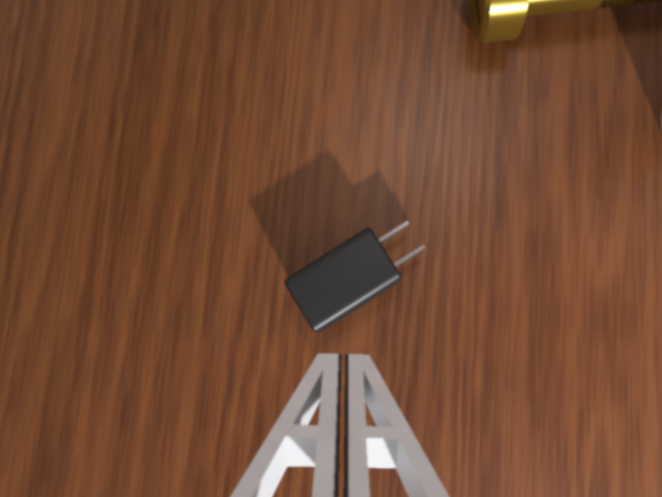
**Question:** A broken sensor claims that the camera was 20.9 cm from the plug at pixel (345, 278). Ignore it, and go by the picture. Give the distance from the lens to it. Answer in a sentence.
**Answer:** The depth of the plug at pixel (345, 278) is 20.4 cm.

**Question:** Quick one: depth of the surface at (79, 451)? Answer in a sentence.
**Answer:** The distance between the lens and the surface at (79, 451) is 22.9 cm.

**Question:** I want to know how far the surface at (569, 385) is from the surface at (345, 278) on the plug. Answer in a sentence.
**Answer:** The direct distance between the surface at (345, 278) on the plug and the surface at (569, 385) works out to 11 cm.

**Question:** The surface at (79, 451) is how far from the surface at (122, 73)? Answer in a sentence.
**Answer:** Measured point to point, the surface at (122, 73) and the surface at (79, 451) are 18.8 cm apart.

